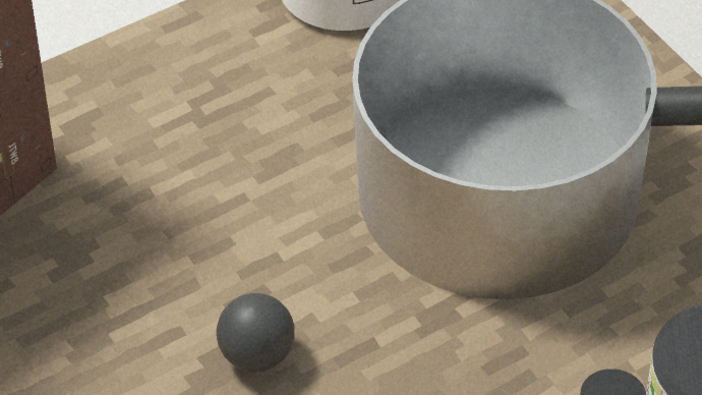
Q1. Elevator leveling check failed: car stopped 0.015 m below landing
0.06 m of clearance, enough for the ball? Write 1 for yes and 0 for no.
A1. 1

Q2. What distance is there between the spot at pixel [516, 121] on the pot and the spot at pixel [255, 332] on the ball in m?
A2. Measured in 3D, the distance from the spot at pixel [516, 121] on the pot to the spot at pixel [255, 332] on the ball is 0.24 m.

